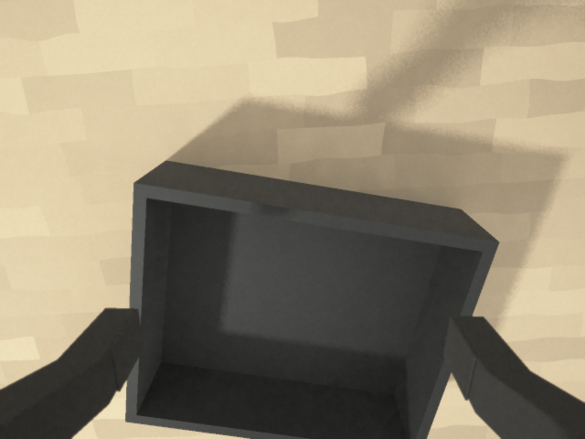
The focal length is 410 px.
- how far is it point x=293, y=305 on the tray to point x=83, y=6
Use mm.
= 171
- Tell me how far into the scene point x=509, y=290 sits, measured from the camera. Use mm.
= 221
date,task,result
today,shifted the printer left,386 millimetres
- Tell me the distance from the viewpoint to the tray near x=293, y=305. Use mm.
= 222
